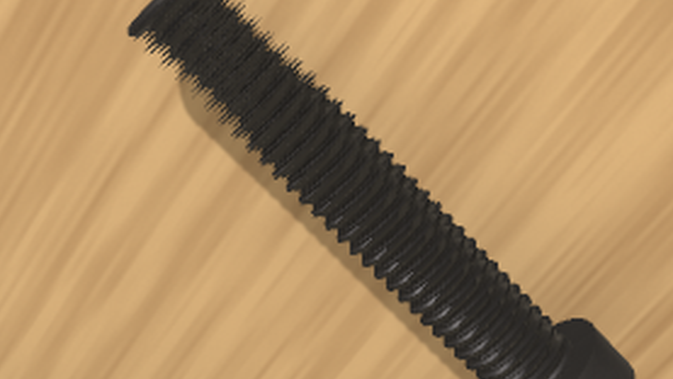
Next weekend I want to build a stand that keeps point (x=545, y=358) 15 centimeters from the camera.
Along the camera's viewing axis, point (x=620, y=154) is 20 centimeters out.
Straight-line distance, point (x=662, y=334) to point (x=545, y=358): 3 centimeters.
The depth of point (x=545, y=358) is 19 centimeters.
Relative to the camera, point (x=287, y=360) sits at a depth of 23 centimeters.
